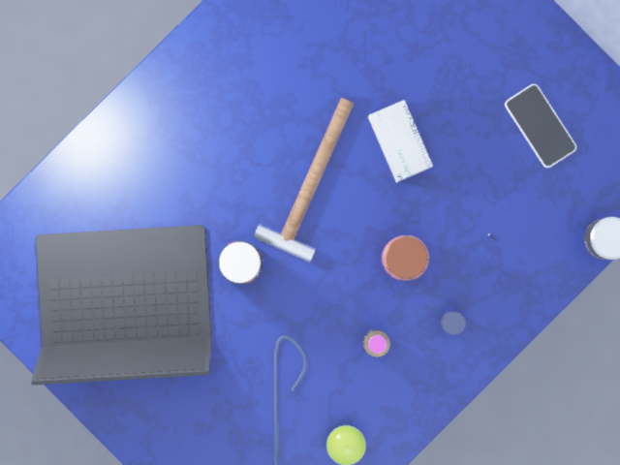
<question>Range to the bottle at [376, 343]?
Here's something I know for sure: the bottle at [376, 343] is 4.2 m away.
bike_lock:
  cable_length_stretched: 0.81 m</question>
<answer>4.2 m</answer>
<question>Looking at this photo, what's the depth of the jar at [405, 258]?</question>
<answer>around 4.19 m</answer>
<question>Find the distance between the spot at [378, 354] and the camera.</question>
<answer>around 4.22 m</answer>
